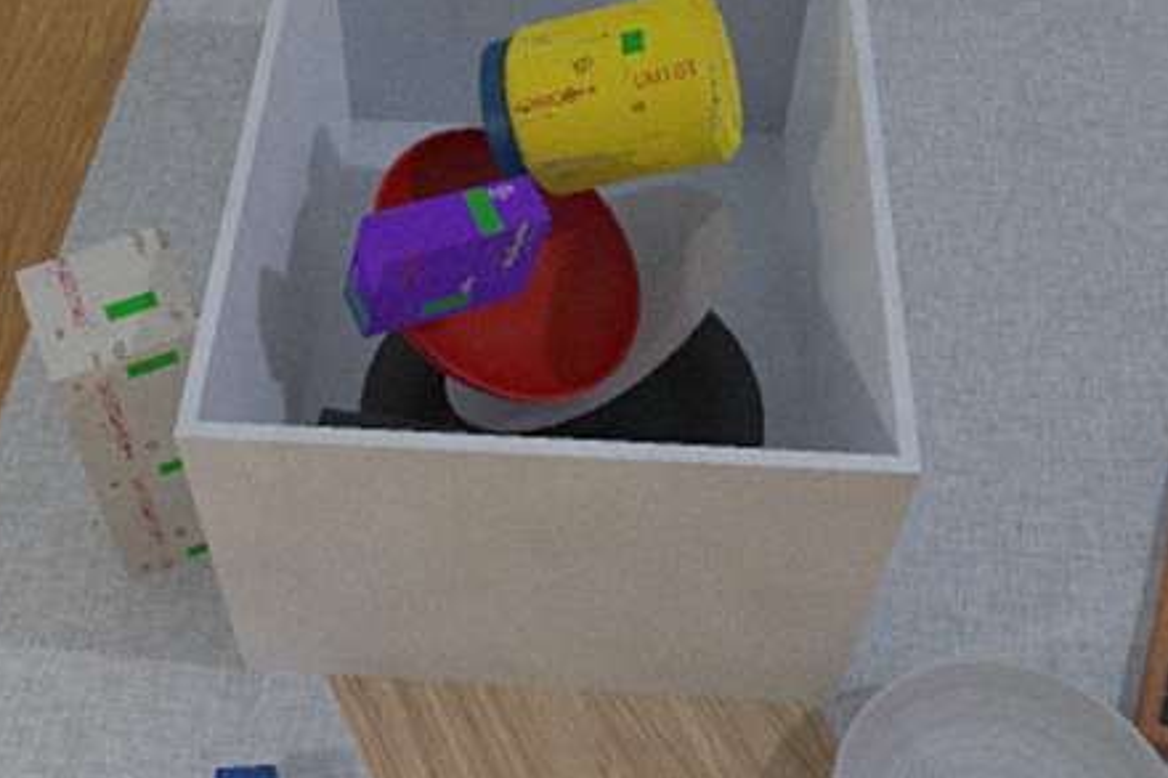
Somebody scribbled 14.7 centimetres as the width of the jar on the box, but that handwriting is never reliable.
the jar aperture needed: 8.6 centimetres
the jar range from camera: 77.8 centimetres
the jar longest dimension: 13 centimetres
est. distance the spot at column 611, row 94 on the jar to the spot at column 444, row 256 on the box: 12.2 centimetres
